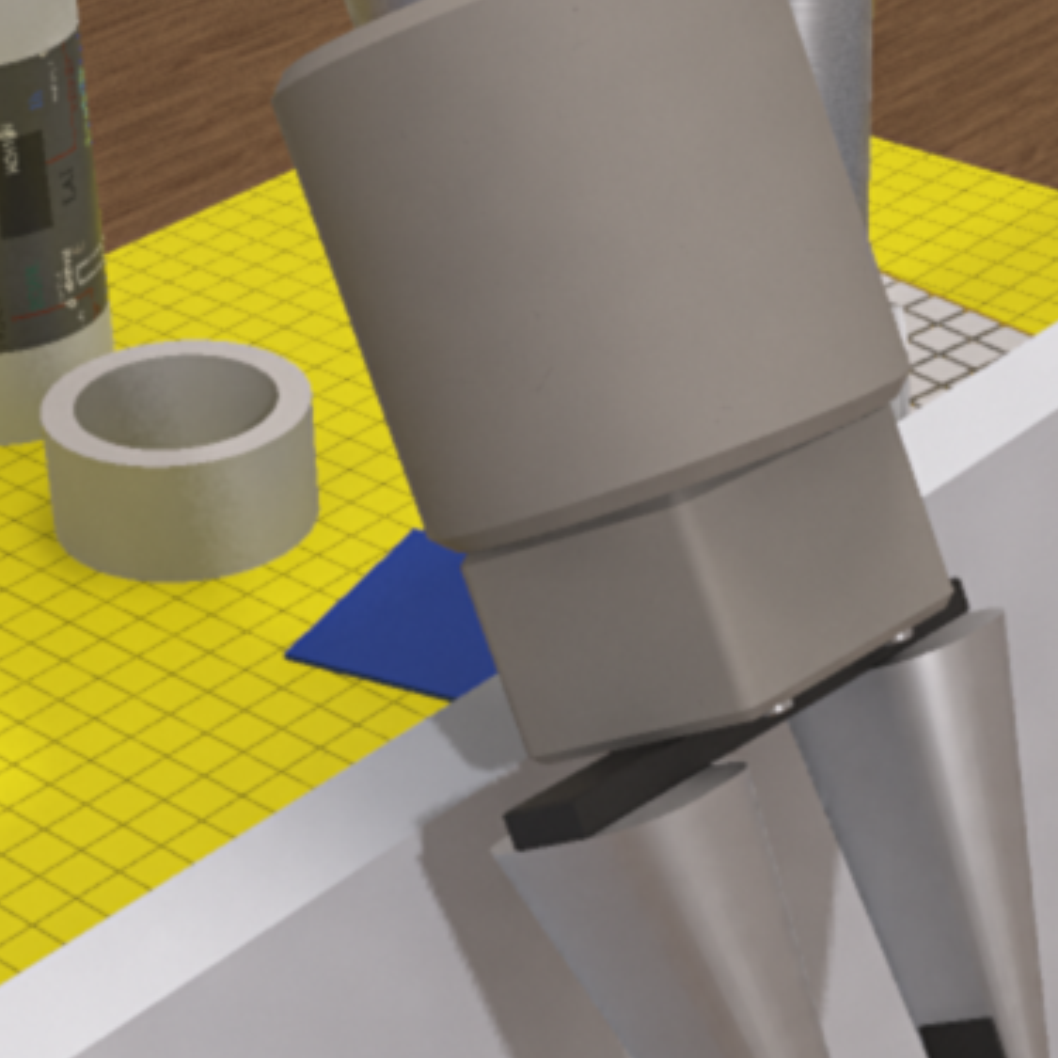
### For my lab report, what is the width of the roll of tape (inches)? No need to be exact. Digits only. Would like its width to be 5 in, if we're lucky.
4

